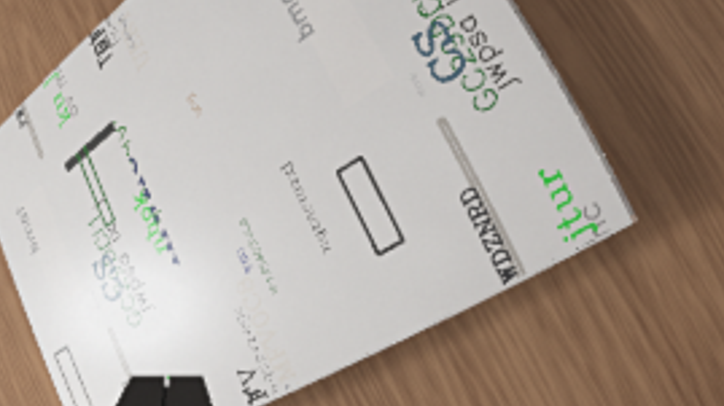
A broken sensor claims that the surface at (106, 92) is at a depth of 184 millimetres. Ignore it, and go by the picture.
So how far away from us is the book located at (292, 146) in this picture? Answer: 212 millimetres
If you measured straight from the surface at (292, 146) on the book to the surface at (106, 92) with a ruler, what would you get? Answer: 78 millimetres
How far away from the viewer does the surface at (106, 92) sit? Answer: 243 millimetres
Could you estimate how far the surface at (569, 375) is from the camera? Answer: 201 millimetres
